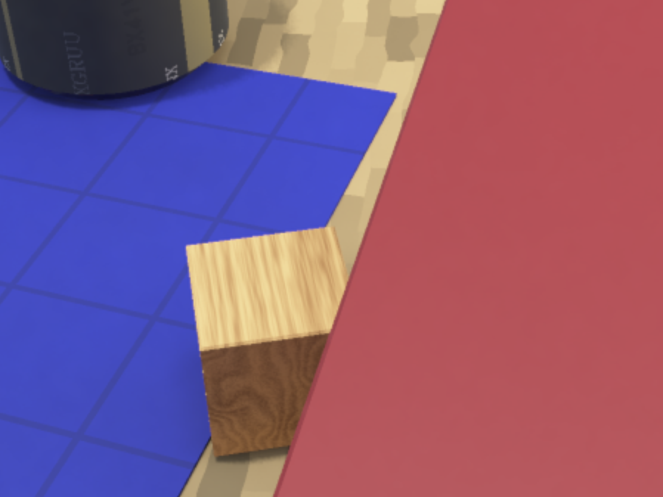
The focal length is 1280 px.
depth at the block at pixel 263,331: 0.27 m
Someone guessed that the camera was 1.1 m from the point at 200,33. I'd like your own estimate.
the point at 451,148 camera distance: 0.21 m
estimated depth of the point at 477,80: 0.22 m
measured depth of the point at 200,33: 0.39 m
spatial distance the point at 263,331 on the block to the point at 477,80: 0.07 m
